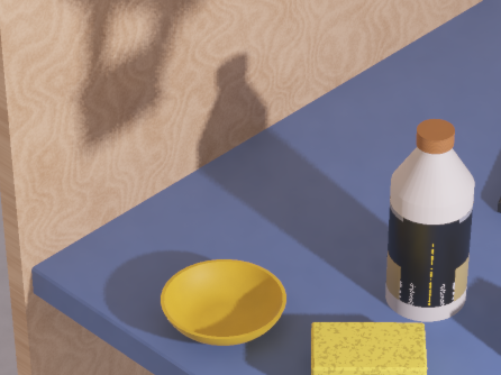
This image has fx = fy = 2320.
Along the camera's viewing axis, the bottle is 1.85 metres out.
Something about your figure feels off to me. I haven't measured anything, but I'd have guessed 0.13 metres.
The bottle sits 1.85 metres from the camera.
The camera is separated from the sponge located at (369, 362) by 1.82 metres.
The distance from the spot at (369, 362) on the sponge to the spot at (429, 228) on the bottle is 0.12 metres.
